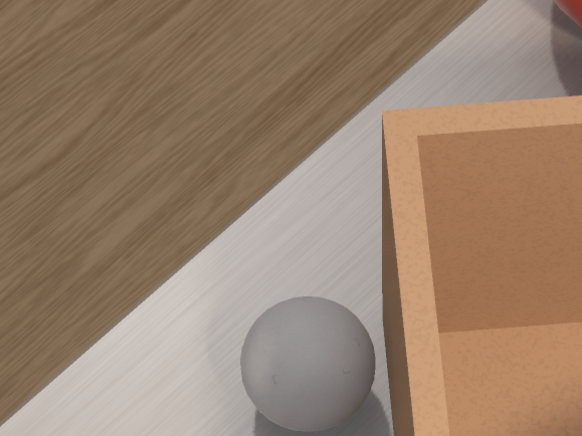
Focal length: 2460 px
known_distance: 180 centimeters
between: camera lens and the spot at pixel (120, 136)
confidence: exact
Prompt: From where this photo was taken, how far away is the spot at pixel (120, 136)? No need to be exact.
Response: 180 centimeters

